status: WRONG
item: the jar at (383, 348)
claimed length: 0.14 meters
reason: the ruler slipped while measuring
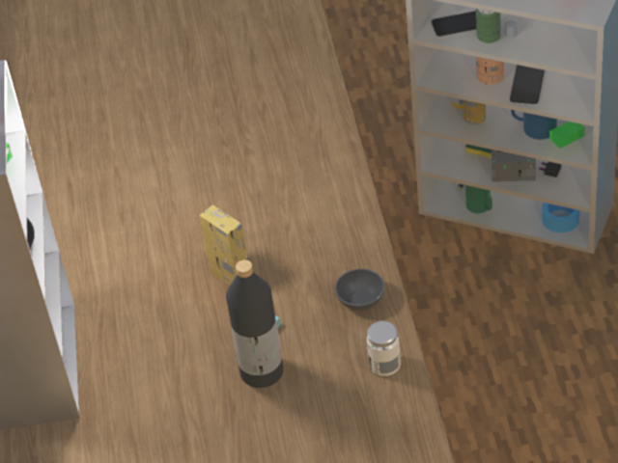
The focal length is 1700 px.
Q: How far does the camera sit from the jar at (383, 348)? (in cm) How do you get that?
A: Real size ≈ 11.2 cm
Endpoints: (380, 321), (386, 375)
Apparent size = sqrt((386 - 380)^2 + (375 - 321)^2) = 54 px
Distance = focal length * real size / apparent size = 1700 * 11.2 / 54 = 352.6 cm
